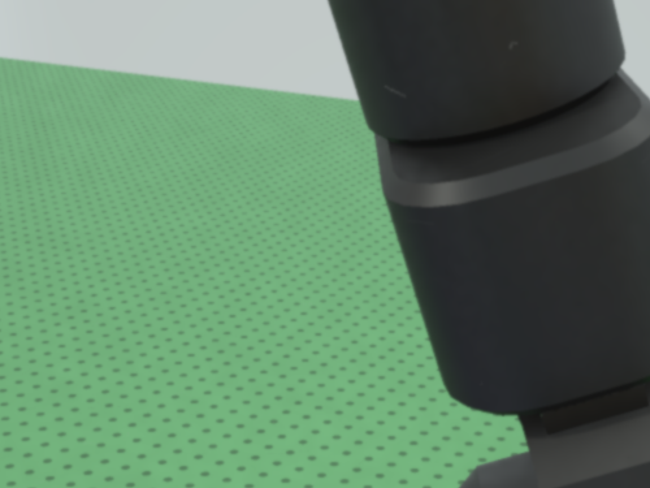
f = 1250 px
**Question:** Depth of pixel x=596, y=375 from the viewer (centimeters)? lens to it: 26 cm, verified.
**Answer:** 26 centimeters

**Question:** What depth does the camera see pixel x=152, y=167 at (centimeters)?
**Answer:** 417.3 centimeters

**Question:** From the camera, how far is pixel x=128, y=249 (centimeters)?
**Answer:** 338.3 centimeters

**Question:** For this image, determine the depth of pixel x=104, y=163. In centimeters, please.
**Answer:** 422 centimeters

